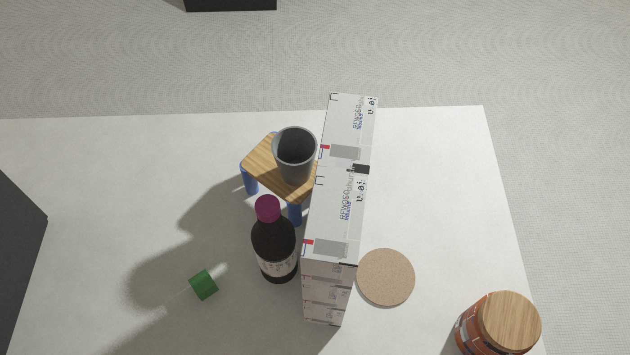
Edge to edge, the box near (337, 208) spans 5.5 cm.
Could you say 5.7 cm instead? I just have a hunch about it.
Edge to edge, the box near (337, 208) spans 5.5 cm.
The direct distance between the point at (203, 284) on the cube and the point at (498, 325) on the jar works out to 41.6 cm.
